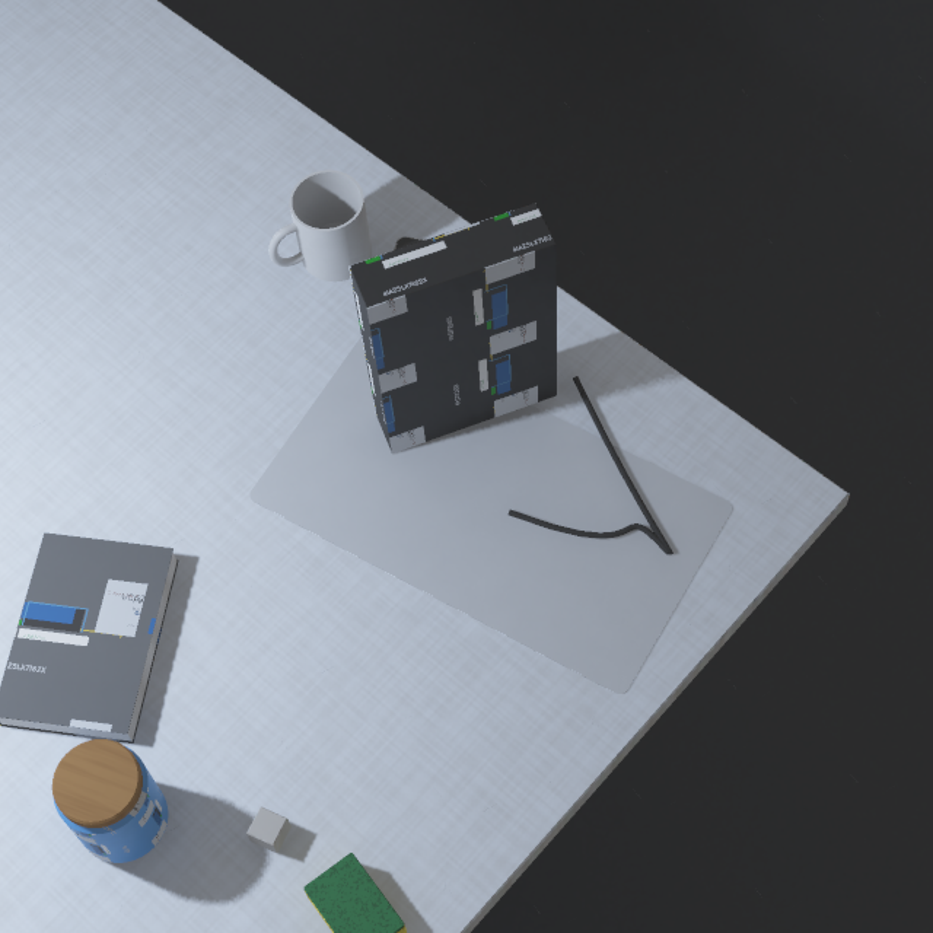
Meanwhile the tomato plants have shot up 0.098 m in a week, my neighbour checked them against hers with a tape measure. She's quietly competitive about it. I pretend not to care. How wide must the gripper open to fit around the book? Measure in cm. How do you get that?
Distance ≈ 182.9 cm
Edge pixels: (19, 620), (155, 654)
Size in the image = √((155 - 19)² + (654 - 620)²) = 140 px
Focal length ≈ 1830 px
Actual size = distance × size in the image / focal length = 182.9 × 140 / 1830 = 14.0 cm
